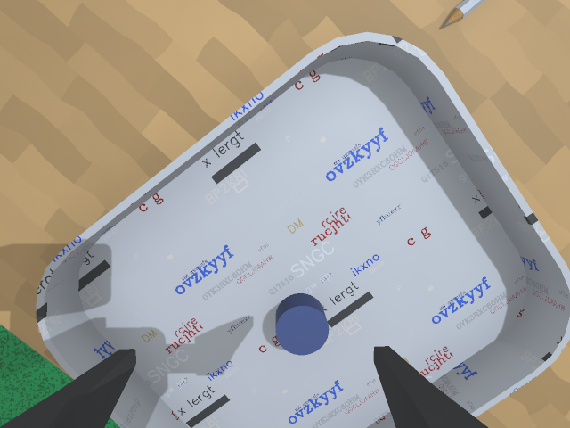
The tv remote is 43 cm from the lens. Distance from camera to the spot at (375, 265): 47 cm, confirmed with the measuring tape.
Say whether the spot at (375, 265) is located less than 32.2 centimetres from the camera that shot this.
No
